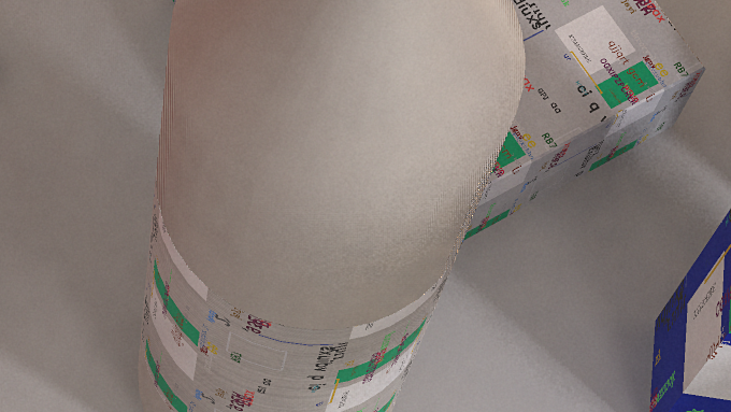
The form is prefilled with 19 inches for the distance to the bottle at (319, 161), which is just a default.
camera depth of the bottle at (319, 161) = 20.2 inches
